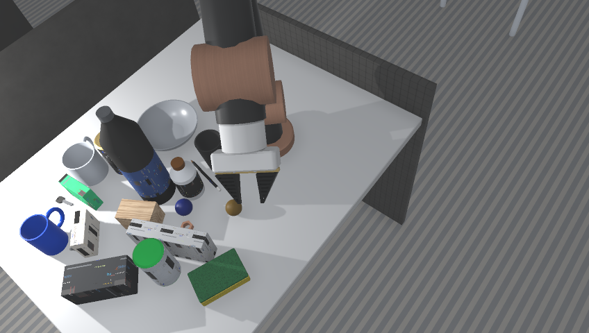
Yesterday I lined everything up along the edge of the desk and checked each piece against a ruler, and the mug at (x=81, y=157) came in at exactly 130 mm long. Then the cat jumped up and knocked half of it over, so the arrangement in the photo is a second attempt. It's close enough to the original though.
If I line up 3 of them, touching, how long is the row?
390 mm

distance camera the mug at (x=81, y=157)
1336 mm

